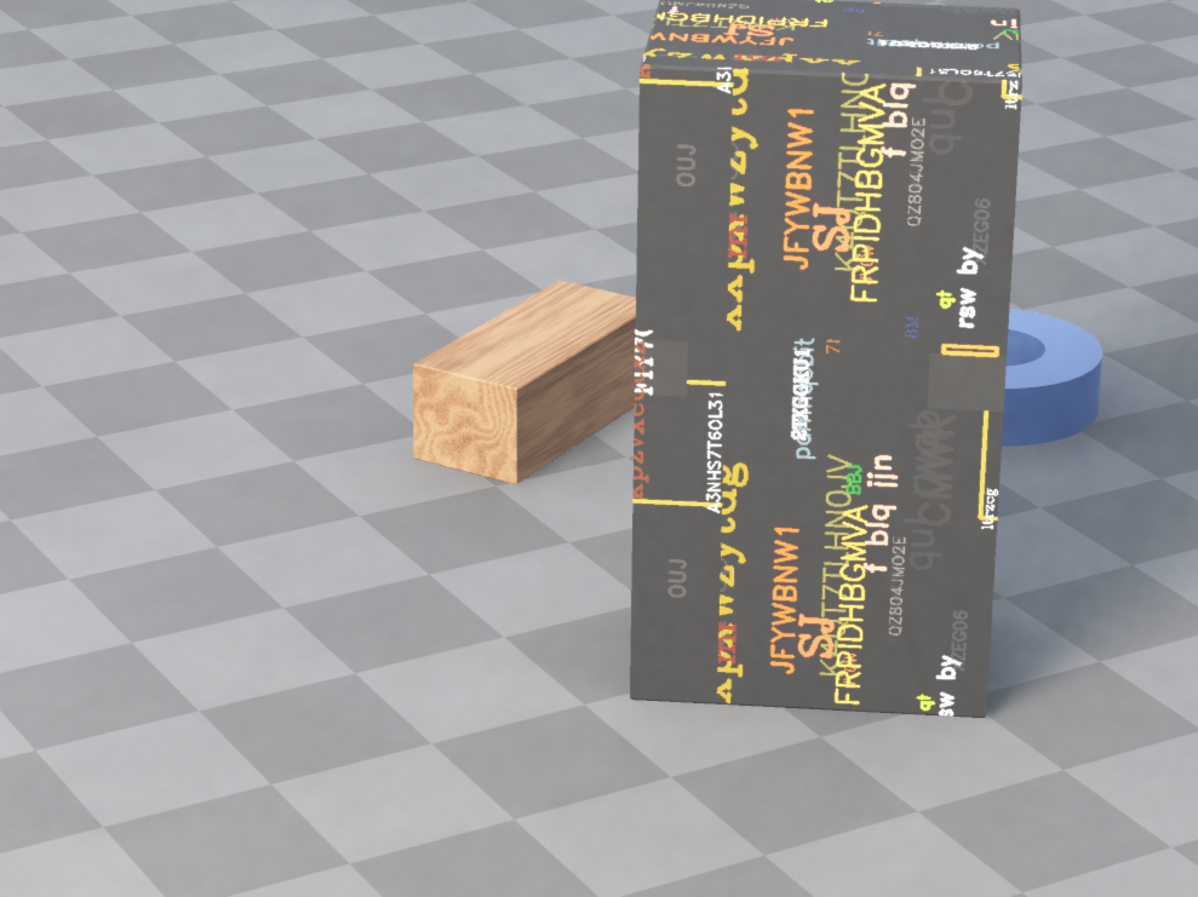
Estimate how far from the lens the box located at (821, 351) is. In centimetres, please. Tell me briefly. That's 90.7 cm.
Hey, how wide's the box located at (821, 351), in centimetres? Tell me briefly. Close to 9.2 cm.
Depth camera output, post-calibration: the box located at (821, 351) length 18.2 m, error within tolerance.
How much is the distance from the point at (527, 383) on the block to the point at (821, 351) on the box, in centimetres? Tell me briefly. Around 17.8 cm, point to point.
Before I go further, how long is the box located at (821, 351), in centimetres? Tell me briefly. 18.2 m can't be right. It looks like about 18.2 cm.
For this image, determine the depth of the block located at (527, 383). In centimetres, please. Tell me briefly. Roughly 106.5 cm from the viewpoint.
